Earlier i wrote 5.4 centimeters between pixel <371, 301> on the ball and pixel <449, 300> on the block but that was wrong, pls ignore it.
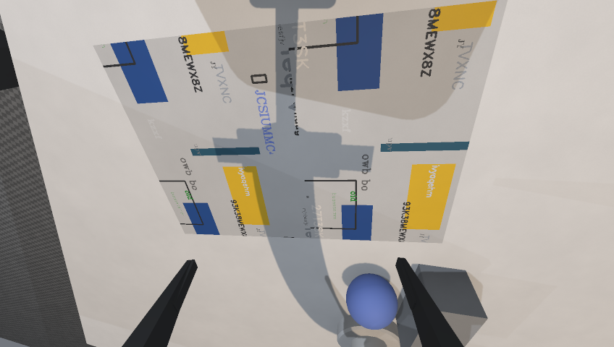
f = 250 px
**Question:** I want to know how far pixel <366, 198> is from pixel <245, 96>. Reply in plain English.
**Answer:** My estimate is 14.5 centimeters.

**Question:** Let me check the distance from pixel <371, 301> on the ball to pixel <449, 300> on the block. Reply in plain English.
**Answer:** I'd say 7.5 centimeters.

